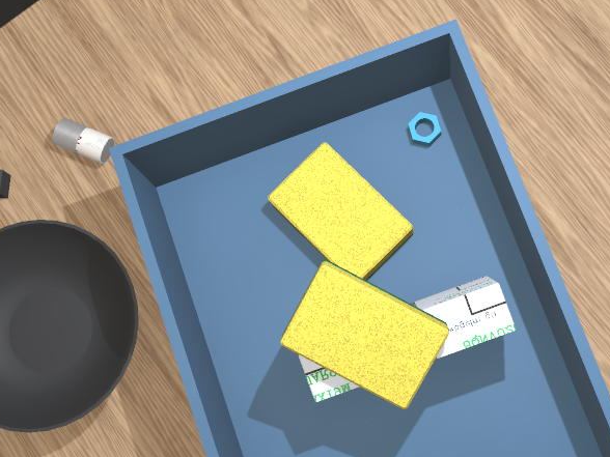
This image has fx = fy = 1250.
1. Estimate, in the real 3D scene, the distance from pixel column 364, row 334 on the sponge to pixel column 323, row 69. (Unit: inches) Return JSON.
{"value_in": 8.5}
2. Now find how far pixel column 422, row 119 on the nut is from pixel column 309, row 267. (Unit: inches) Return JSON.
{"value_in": 6.5}
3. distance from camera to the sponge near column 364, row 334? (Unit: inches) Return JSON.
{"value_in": 38}
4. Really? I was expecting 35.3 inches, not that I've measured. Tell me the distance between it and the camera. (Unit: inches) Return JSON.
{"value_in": 38}
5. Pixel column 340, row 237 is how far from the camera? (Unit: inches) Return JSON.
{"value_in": 42.1}
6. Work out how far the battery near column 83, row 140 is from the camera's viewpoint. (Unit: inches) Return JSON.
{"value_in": 44.1}
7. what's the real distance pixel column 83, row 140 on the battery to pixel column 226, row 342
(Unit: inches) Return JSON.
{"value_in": 8.8}
